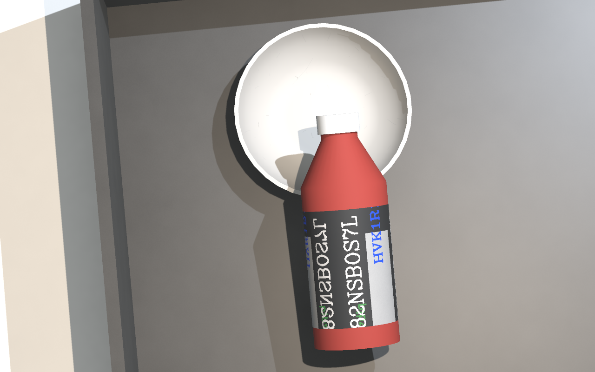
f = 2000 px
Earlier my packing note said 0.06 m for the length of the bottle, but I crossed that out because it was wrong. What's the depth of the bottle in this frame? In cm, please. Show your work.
Actual span ≈ 16.3 cm
Endpoints: (337, 114), (357, 349)
Span in the image = √((357 - 337)² + (349 - 114)²) = 236 px
Distance from the camera = focal length × actual span / span in the image = 2000 × 16.3 / 236 = 138.1 cm
